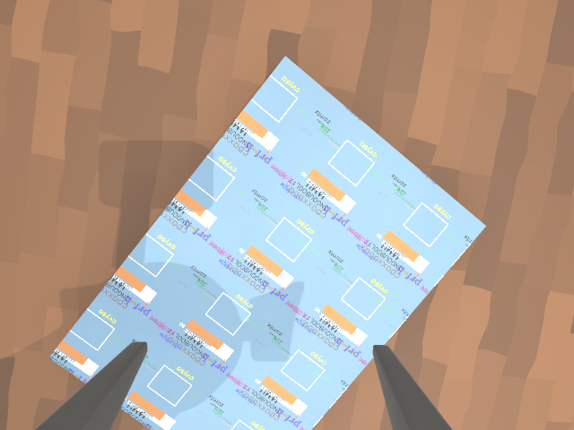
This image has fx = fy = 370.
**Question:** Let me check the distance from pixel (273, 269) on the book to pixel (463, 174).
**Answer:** 0.142 metres

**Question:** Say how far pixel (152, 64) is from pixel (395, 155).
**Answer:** 0.164 metres

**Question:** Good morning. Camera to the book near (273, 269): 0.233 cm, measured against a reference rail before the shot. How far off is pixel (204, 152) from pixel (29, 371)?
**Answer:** 0.193 metres

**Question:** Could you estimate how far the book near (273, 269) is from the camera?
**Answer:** About 0.233 metres, going by the photo. Is 0.233 cm a typo?

